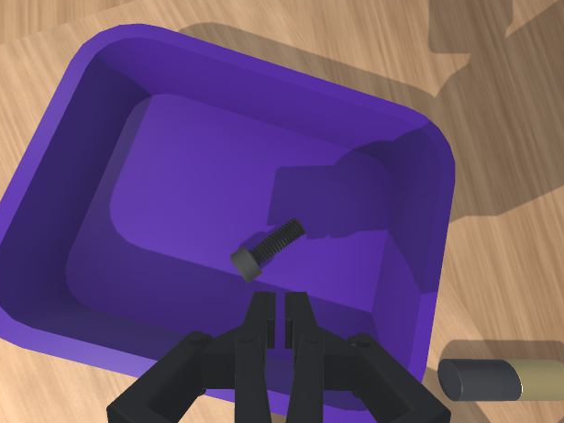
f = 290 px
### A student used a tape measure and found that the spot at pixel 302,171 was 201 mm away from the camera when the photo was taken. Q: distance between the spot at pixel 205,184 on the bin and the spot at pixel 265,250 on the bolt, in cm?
5.9 cm

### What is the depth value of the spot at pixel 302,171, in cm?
20.1 cm

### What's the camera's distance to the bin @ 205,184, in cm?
19.2 cm

